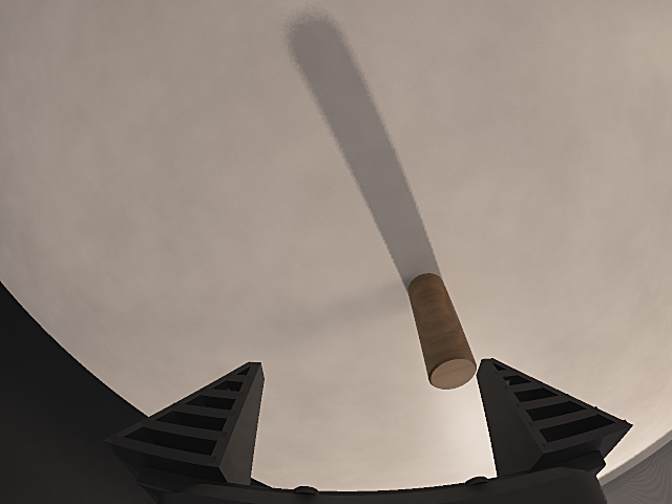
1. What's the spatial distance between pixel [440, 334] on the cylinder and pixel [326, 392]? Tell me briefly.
Approximately 0.14m.
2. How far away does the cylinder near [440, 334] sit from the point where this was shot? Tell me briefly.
About 0.154m.
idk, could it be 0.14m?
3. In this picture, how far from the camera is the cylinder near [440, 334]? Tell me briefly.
Depth: 0.154m.
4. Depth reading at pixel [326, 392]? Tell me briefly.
I'd say 0.258m.
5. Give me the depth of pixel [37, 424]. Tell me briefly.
0.297m or so.
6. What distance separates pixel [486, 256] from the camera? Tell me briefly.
Close to 0.195m.
